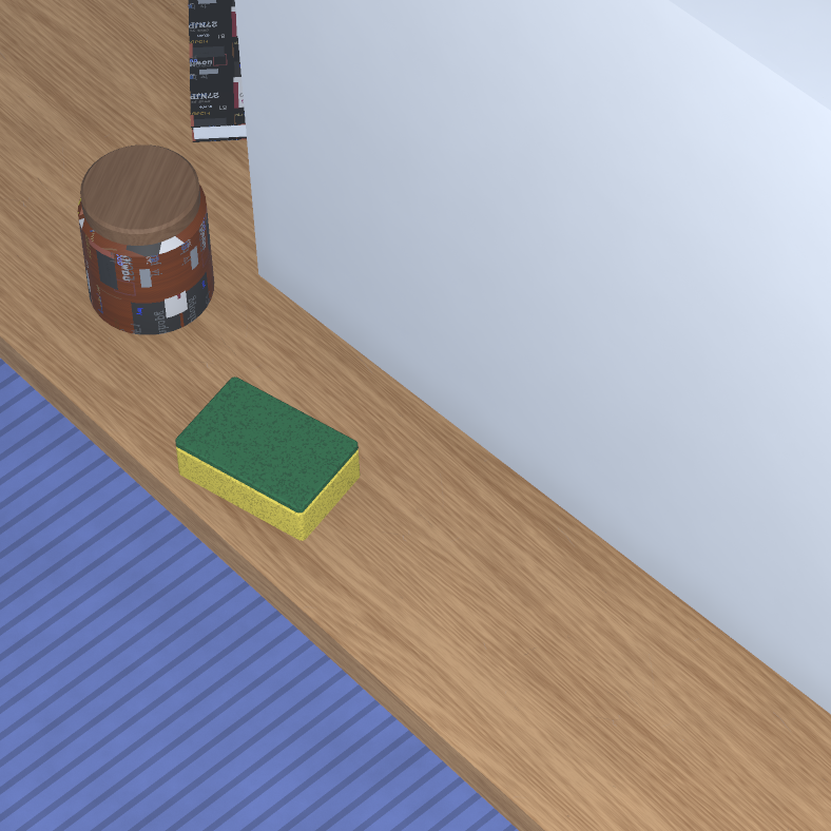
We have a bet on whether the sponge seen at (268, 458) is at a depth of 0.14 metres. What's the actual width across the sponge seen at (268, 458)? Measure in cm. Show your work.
Distance ≈ 251.9 cm
Edges: (240, 506), (294, 408)
Apparent span = √((294 − 240)² + (506 − 408)²) = 112 px
Focal length ≈ 4070 px
True span = distance × apparent span / focal length = 251.9 × 112 / 4070 = 6.9 cm
